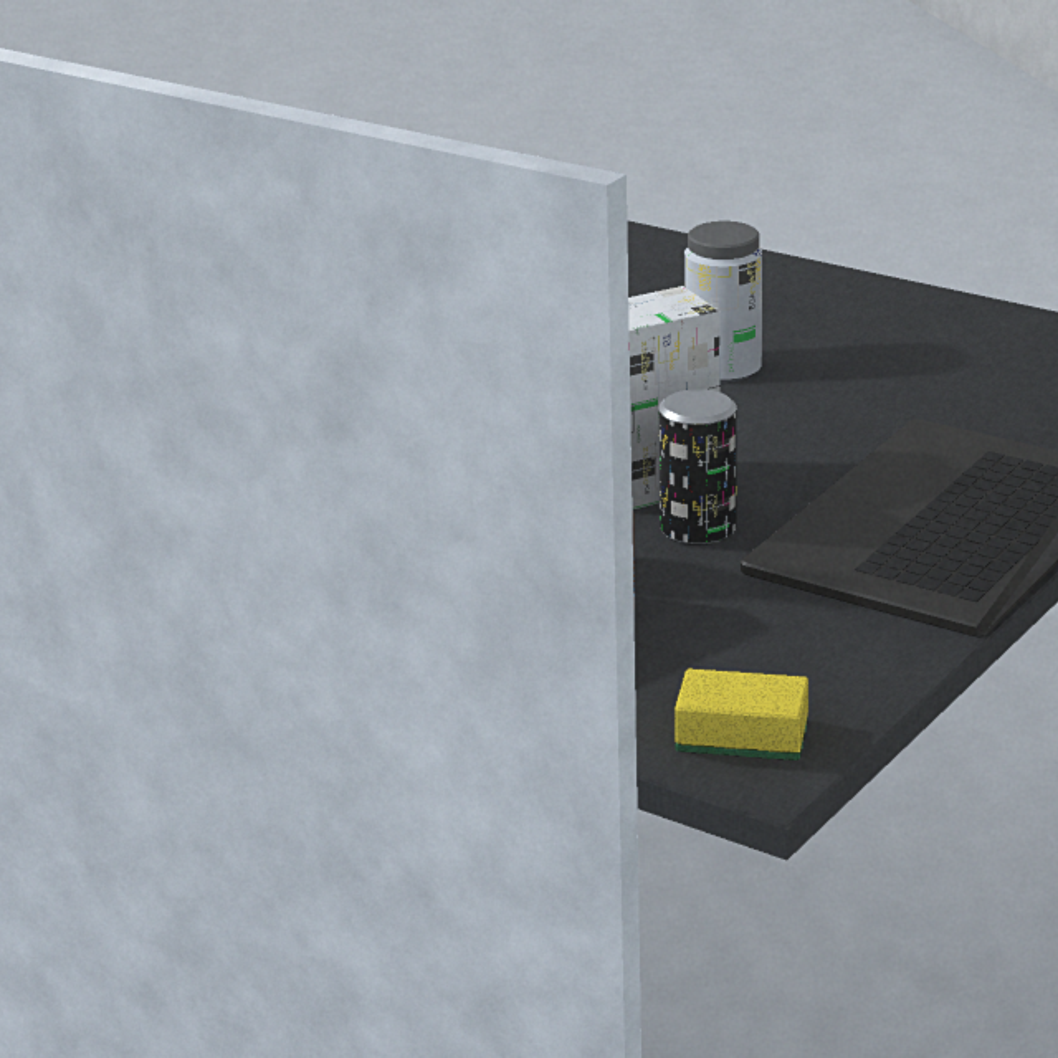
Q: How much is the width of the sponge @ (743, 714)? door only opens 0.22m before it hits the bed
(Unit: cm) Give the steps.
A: Distance from the camera ≈ 202.6 cm
Edge pixels: (738, 754), (744, 673)
Apparent size = √((744 − 738)² + (754 − 673)²) = 81 px
Focal length ≈ 2690 px
Physical size = distance from the camera × apparent size / focal length = 202.6 × 81 / 2690 = 6.1 cm
